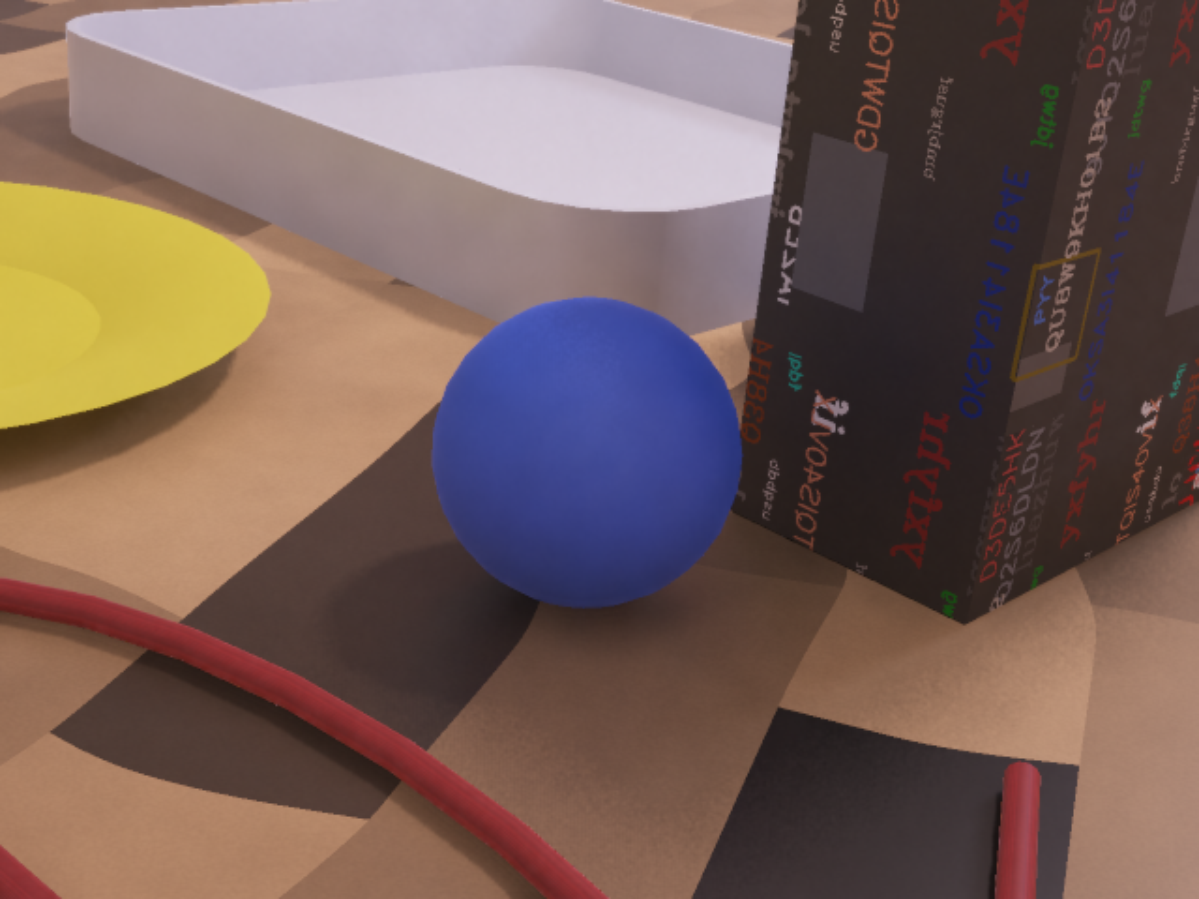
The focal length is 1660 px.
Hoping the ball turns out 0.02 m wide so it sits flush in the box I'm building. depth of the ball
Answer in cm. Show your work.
Real size: about 5.5 cm
Opposite edges: (477, 561), (696, 343)
Size in pixels = sqrt((696 - 477)^2 + (561 - 343)^2) = 309 px
Distance = focal length * real size / size in pixels = 1660 * 5.5 / 309 = 29.5 cm
